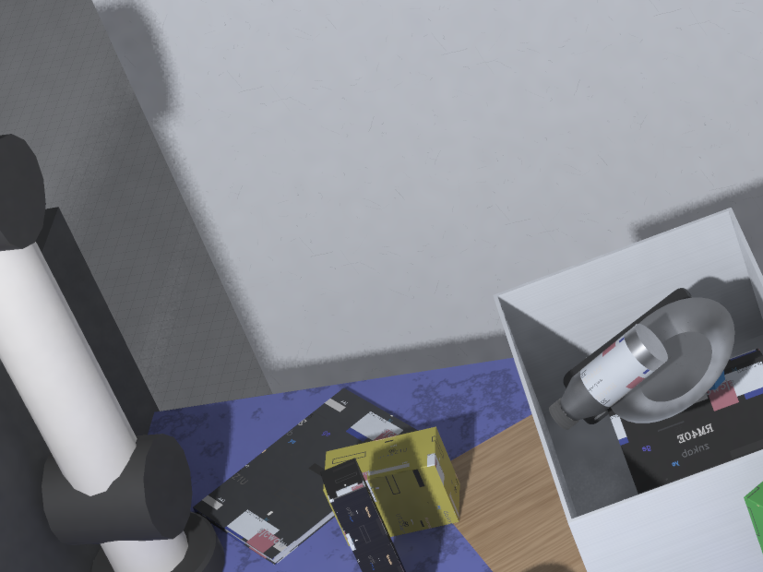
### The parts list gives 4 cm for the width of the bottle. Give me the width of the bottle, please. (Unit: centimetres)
4

